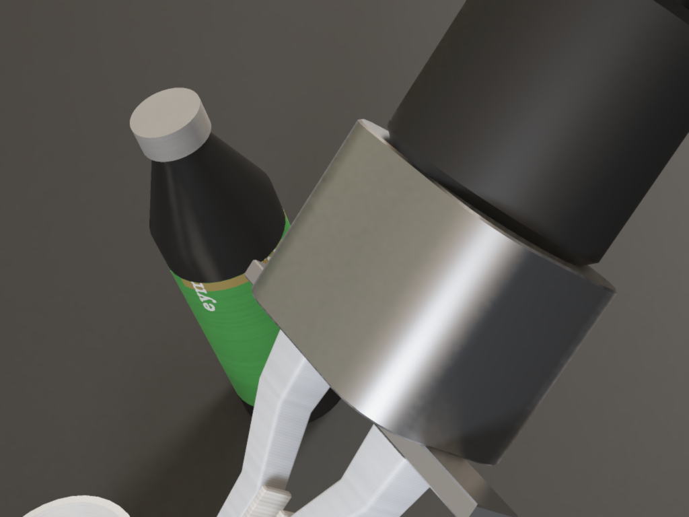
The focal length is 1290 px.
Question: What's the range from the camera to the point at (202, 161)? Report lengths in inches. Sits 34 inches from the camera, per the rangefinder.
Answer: 34 inches.

